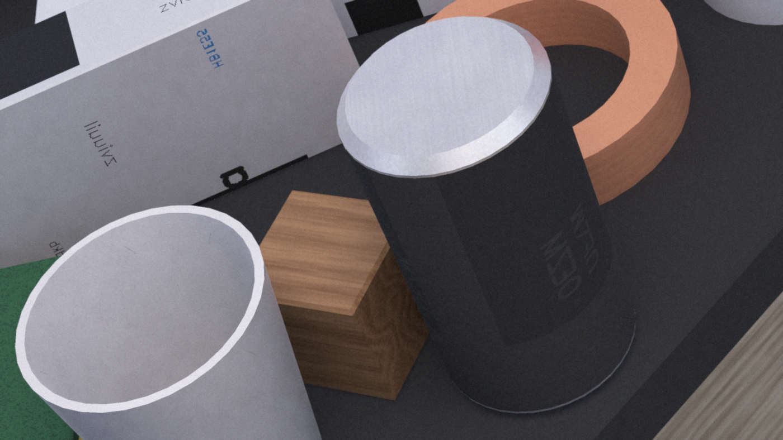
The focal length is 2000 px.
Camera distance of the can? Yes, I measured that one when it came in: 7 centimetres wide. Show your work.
True size: about 7.0 cm, as given
Edges: (391, 249), (590, 181)
Size in pixels = sqrt((590 - 391)^2 + (249 - 181)^2) = 210 px
Depth = focal length * true size / size in pixels = 2000 * 7.0 / 210 = 66.7 cm
